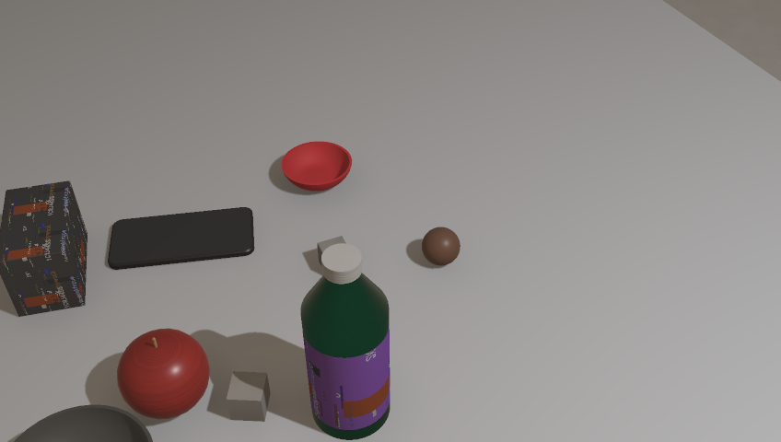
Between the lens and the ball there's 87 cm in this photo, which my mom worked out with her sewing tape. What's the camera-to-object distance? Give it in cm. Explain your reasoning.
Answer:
Distance from the camera ≈ 87.0 cm (as stated)
So the depth is 87.0 cm.
